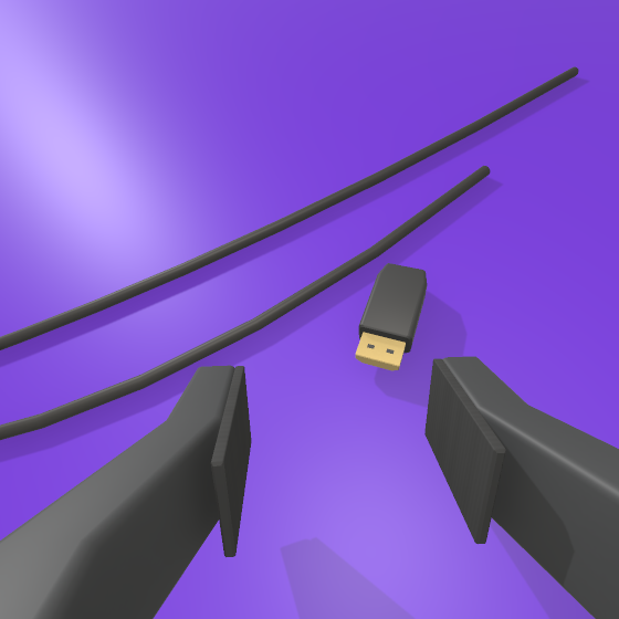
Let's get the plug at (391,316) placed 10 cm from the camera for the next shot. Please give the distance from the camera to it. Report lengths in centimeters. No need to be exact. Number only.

13

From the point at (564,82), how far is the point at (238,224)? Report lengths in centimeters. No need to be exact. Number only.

19

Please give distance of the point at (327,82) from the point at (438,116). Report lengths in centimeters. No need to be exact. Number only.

8

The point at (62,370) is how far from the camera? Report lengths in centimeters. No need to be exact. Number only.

14

